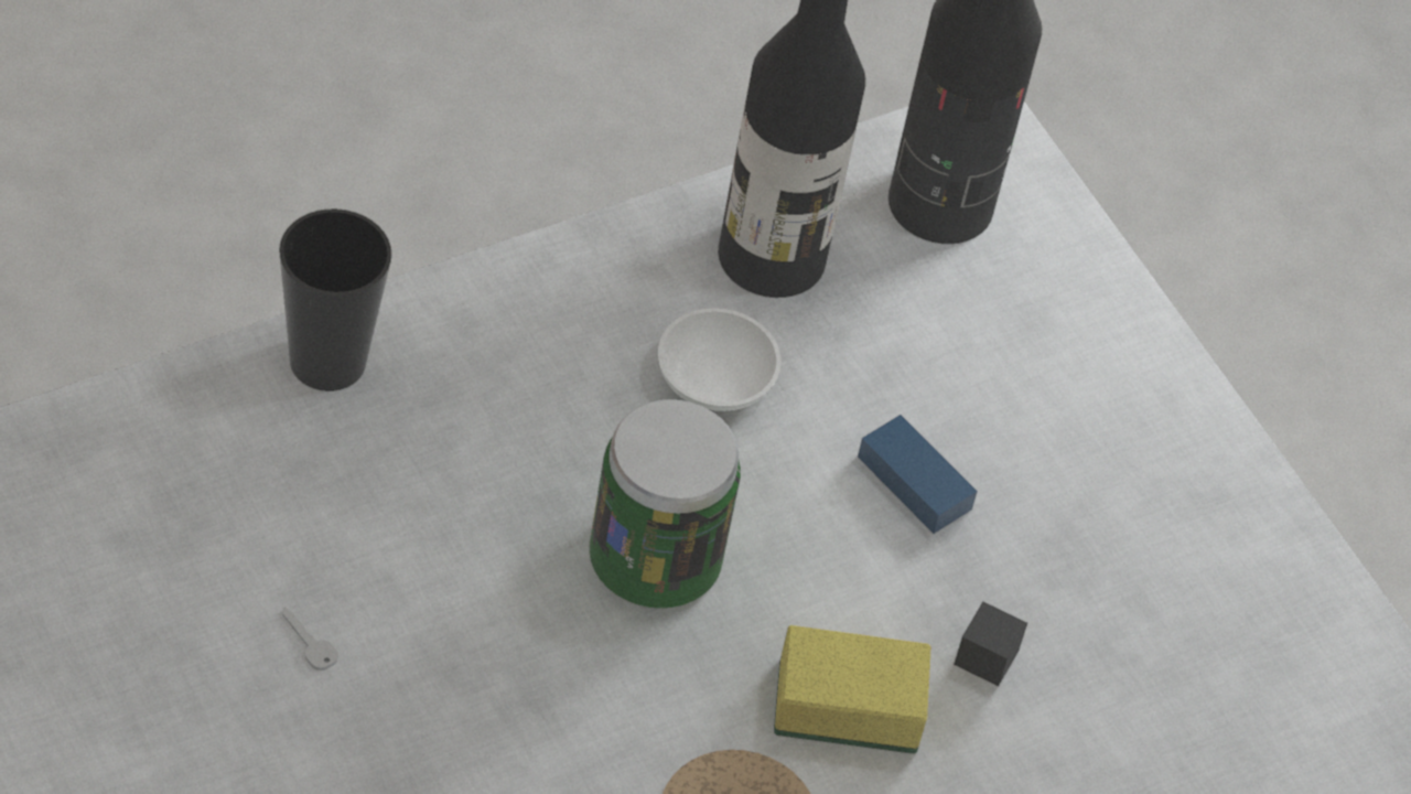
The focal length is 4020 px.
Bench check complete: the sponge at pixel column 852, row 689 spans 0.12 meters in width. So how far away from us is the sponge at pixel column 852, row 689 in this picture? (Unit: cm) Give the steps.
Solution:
Real size = 12.0 cm, as given
Endpoints: (778, 679), (928, 699)
Size in pixels = √((928 − 778)² + (699 − 679)²) = 151 px
Depth = focal length × real size / size in pixels = 4020 × 12.0 / 151 = 319.5 cm
